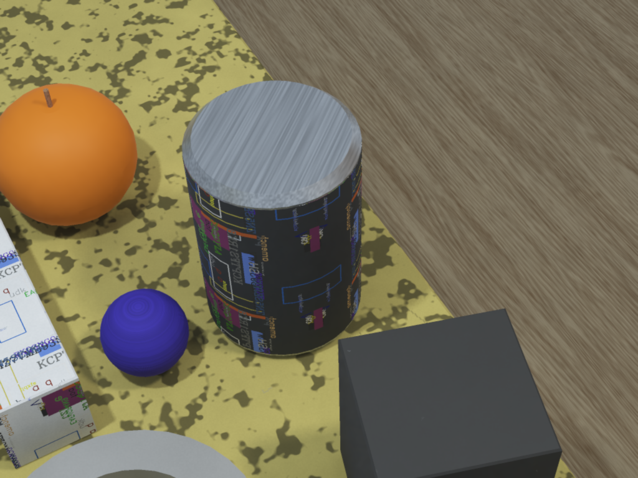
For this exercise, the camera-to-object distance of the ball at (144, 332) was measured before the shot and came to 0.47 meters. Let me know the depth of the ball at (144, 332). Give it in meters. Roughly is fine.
0.47
